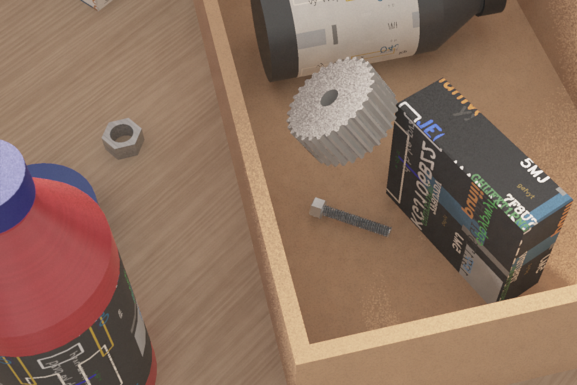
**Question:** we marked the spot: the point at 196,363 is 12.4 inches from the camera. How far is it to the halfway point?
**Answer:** 6.2 inches

